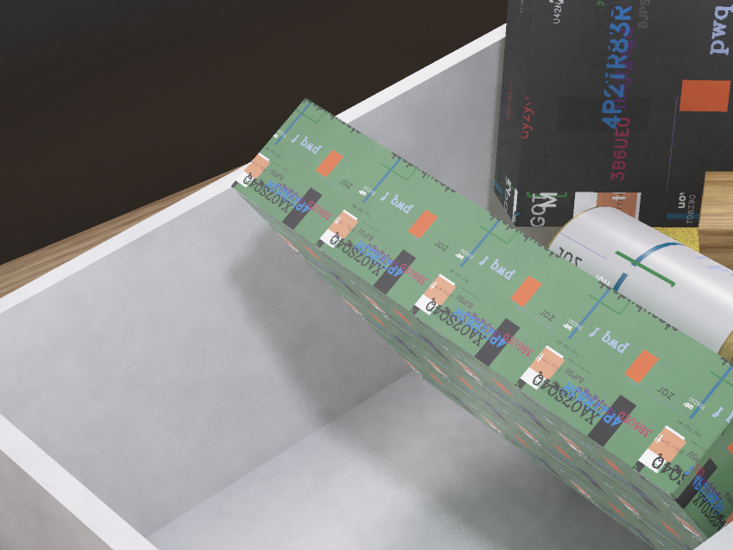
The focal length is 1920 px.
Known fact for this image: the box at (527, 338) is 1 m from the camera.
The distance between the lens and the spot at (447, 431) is 1.409 m.
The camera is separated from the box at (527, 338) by 1 m.
